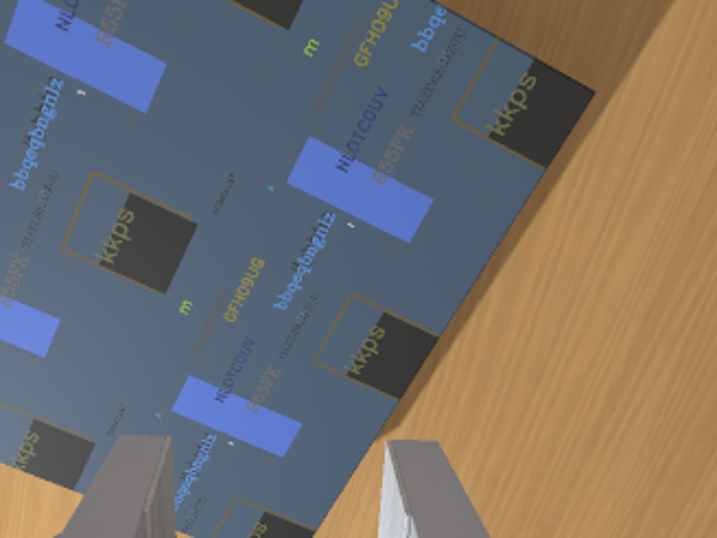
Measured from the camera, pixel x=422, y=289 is 17.5 cm away.
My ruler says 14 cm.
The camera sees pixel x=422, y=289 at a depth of 14 cm.
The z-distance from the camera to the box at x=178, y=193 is 12.5 cm.
